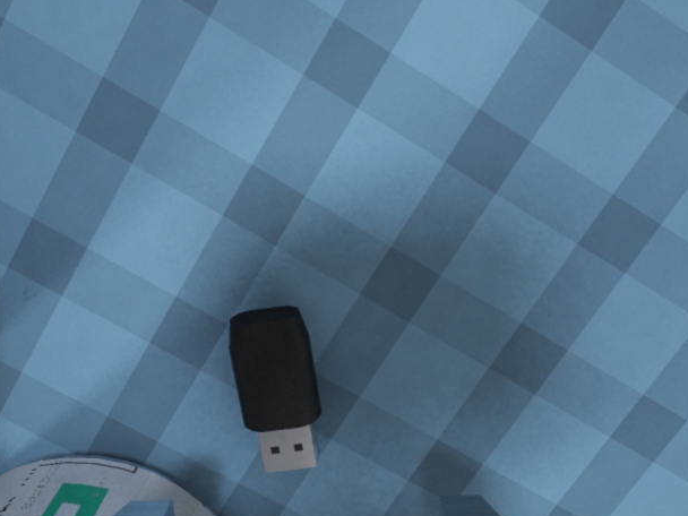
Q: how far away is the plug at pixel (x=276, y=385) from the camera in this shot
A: 0.161 metres.
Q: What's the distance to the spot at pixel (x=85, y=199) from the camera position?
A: 0.16 metres.
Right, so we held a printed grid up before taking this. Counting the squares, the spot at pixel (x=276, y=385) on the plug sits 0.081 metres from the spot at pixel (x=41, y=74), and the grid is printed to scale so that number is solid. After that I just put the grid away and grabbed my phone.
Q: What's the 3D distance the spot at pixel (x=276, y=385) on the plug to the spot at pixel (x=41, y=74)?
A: 0.081 metres.
